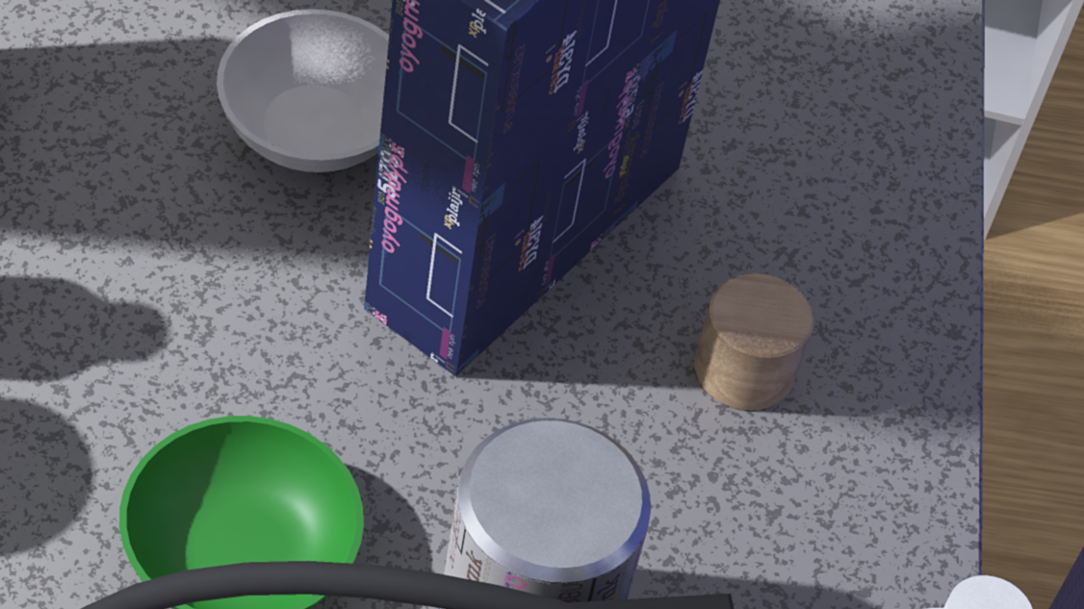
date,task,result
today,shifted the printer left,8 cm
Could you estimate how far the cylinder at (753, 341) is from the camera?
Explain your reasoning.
True size ≈ 4.5 cm
Endpoints: (703, 325), (802, 358)
Size in pixels = √((802 - 703)² + (358 - 325)²) = 104 px
Focal length ≈ 2540 px
Depth = focal length × true size / size in pixels = 2540 × 4.5 / 104 = 109.9 cm
